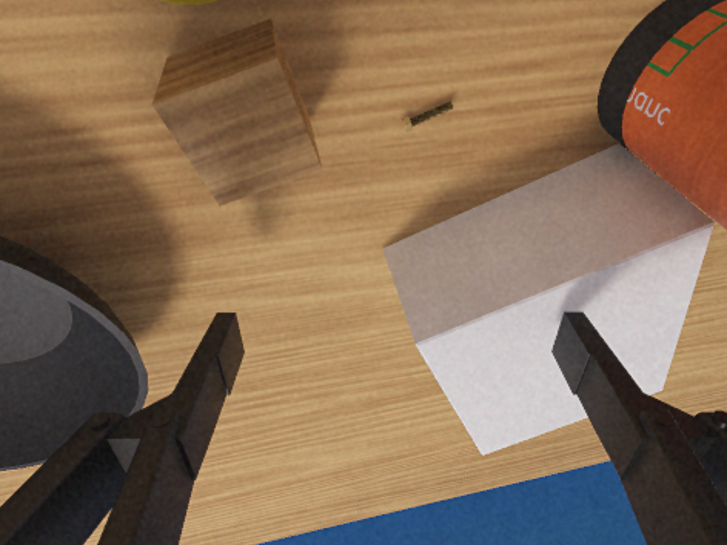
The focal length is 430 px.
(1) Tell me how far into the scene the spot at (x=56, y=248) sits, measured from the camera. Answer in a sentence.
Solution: The camera sees the spot at (x=56, y=248) at a depth of 6 in.
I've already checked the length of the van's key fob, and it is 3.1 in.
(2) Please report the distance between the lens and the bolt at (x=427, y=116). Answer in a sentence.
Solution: The bolt at (x=427, y=116) has a depth from the camera of 5.6 in.
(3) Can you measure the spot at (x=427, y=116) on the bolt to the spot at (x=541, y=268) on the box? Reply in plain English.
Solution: Straight-line distance, the spot at (x=427, y=116) on the bolt to the spot at (x=541, y=268) on the box: 2.5 in.
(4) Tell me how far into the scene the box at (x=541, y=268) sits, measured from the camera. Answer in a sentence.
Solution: The box at (x=541, y=268) sits 5.8 in from the camera.
